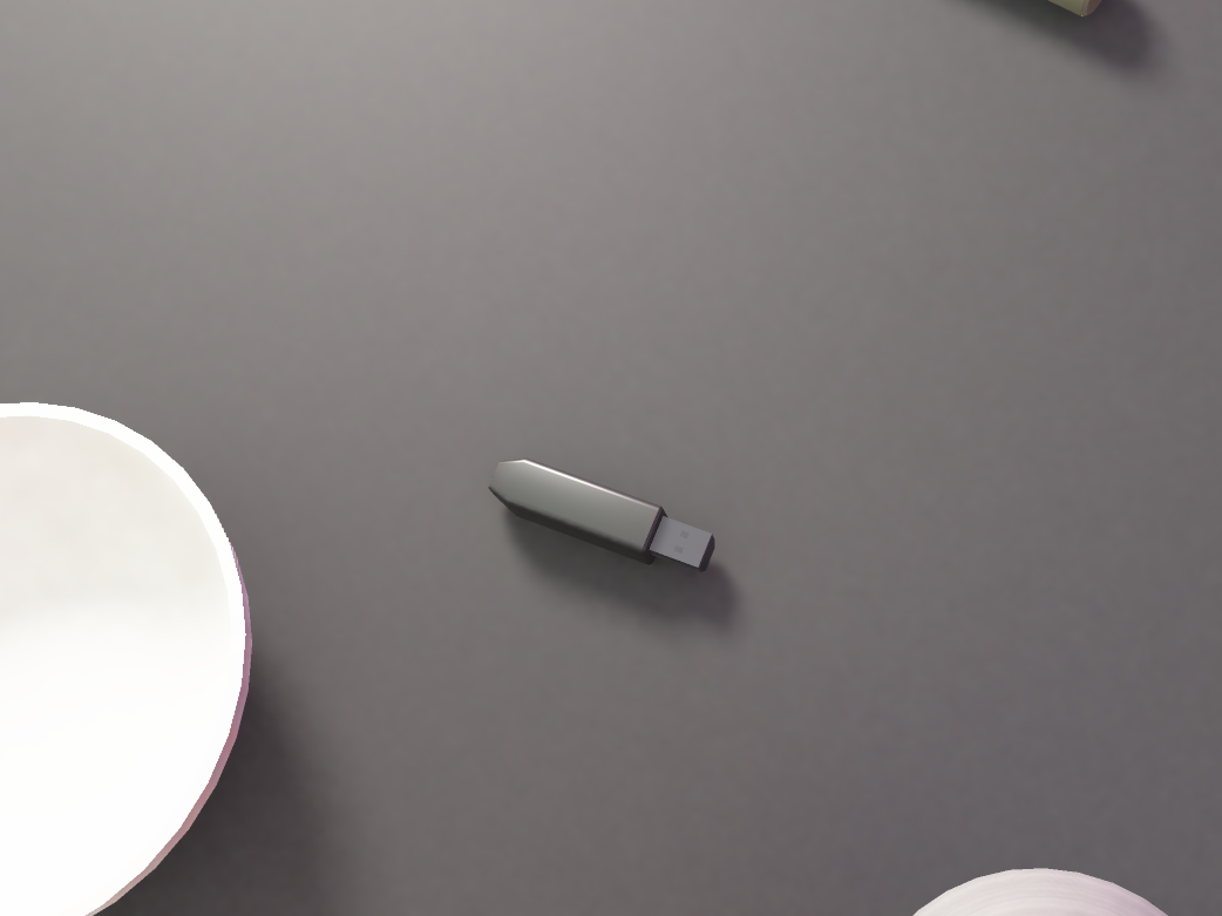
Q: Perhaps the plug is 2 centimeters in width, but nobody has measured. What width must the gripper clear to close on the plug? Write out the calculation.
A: Distance ~ 38.8 cm
Edge pixels: (591, 543), (612, 488)
Size in the image = sqrt((612 - 591)**2 + (543 - 488)**2) = 59 px
Focal length ~ 1790 px
Physical size = distance * size in the image / focal length = 38.8 * 59 / 1790 = 1.3 cm
